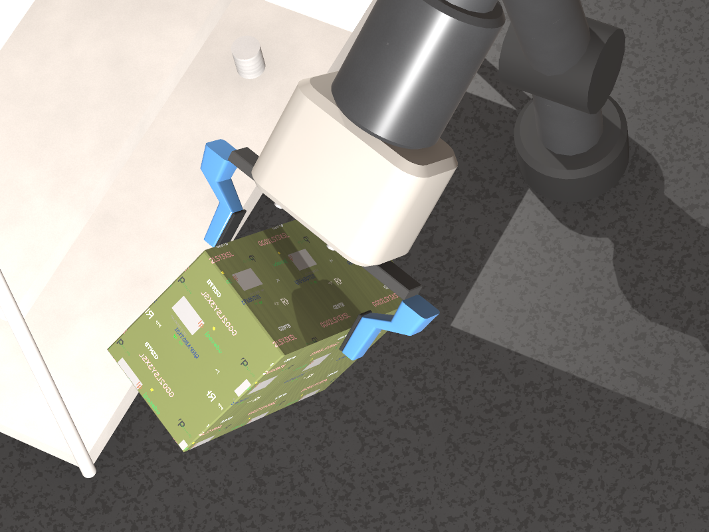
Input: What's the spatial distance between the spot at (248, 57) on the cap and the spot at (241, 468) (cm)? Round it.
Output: approx 28 centimetres
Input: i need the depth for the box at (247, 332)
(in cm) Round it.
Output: Approximately 126 centimetres.
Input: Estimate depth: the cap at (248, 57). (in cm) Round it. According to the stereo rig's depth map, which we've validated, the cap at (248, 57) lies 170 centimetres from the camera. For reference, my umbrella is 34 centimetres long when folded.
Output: The camera is 170 centimetres from the cap at (248, 57).
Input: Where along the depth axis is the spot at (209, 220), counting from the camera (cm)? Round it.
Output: Depth: 167 centimetres.
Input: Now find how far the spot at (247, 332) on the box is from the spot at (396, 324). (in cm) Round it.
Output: I get 7 centimetres.
